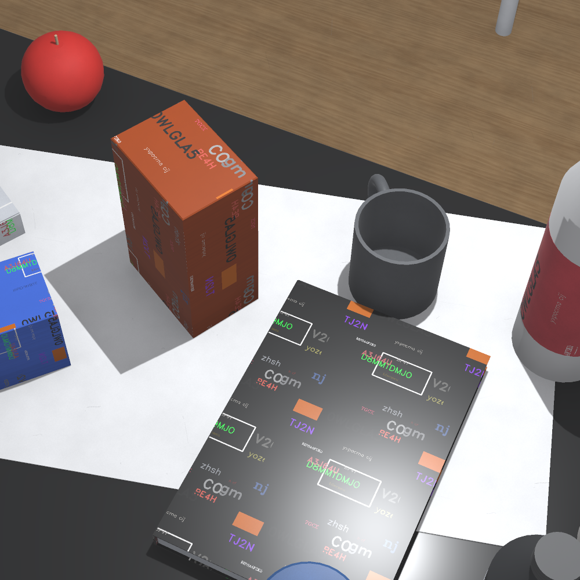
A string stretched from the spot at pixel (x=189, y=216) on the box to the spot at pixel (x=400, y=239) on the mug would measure 23.5 cm.
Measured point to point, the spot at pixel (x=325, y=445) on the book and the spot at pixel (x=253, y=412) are 6 cm apart.
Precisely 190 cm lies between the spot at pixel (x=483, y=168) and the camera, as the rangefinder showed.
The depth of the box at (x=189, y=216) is 84 cm.
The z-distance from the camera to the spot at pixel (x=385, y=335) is 95.5 cm.
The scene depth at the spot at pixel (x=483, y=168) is 190 cm.
